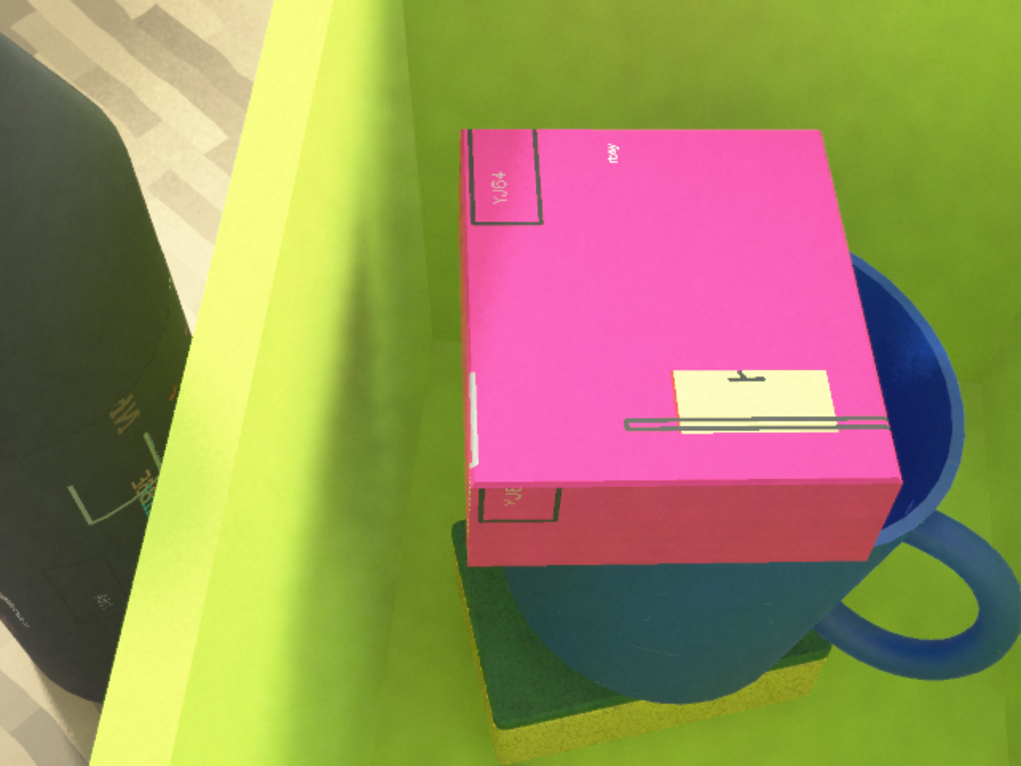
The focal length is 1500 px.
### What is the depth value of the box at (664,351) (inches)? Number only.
11.2

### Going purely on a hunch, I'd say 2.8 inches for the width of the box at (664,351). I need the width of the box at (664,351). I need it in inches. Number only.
3.1

